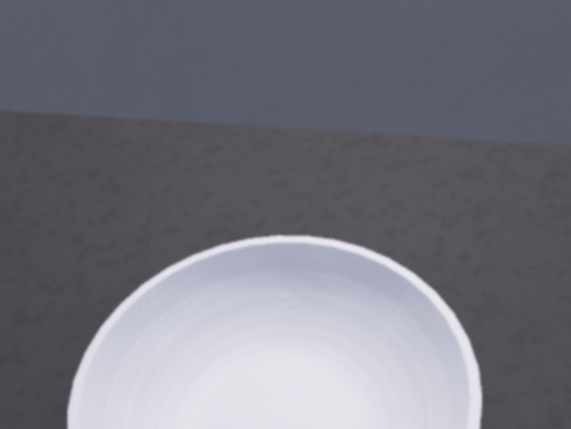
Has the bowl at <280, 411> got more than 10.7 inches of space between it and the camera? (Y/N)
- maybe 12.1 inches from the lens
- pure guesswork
N
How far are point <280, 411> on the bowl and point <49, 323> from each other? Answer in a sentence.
The vector from point <280, 411> on the bowl to point <49, 323> has a length of 4.3 inches.
